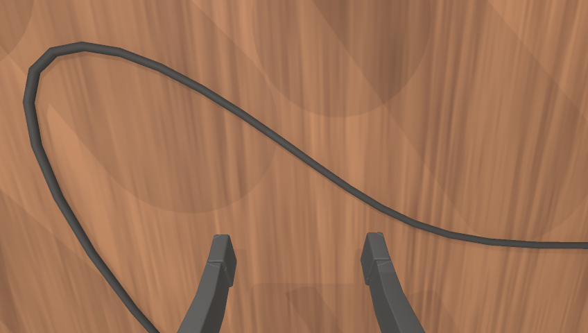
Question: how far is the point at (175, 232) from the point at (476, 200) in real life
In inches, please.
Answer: 7.4 inches.

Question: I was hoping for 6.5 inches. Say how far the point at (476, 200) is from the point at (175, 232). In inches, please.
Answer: 7.4 inches.

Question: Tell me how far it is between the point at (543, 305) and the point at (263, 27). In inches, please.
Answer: 10.5 inches.

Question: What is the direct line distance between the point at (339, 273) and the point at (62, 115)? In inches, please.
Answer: 7.3 inches.

